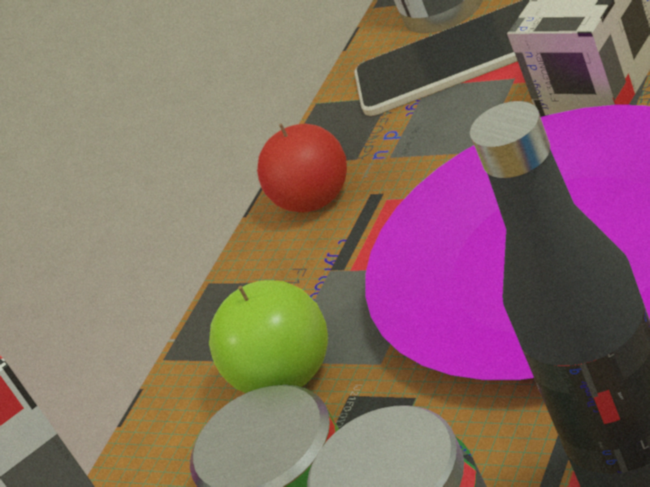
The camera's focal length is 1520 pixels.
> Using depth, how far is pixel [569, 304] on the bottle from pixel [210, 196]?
I'd say 214.8 centimeters.
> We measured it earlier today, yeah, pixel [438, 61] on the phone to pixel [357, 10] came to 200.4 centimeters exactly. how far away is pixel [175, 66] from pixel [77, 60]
31.7 centimeters
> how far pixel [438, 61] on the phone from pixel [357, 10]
Using the given value, 200.4 centimeters.
